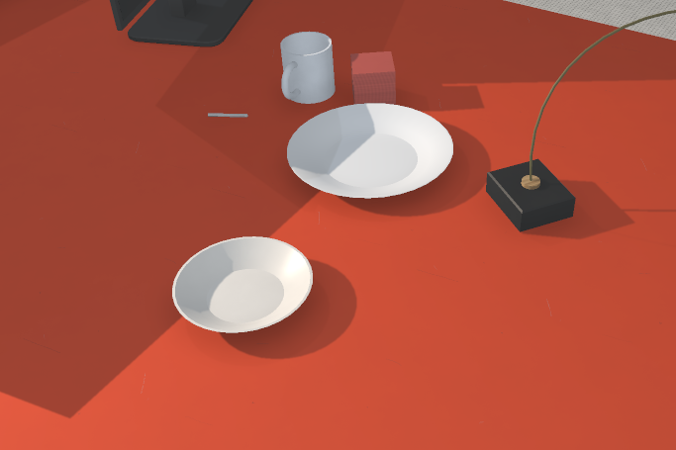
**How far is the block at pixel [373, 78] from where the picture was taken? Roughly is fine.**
I'd estimate 122 centimetres.

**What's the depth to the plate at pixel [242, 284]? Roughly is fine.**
Close to 97 centimetres.

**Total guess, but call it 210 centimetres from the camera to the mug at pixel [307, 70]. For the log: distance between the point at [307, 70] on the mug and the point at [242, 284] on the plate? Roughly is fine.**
Estimated: 40 centimetres.

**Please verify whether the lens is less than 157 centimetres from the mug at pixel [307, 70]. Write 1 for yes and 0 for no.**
1

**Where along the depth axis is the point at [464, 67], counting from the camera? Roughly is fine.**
The point at [464, 67] sits about 133 centimetres away.

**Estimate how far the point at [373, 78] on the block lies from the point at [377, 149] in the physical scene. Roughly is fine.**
Roughly 12 centimetres in a straight line.

